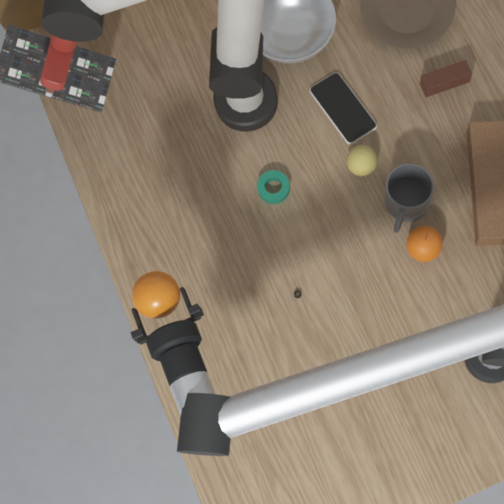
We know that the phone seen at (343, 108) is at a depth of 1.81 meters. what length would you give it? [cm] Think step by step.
Distance ≈ 181.0 cm, as given
Edge pixels: (322, 80), (364, 136)
Apparent span = √((364 - 322)² + (136 - 80)²) = 70 px
Focal length ≈ 950 px
Real span = distance × apparent span / focal length = 181.0 × 70 / 950 = 13.3 cm
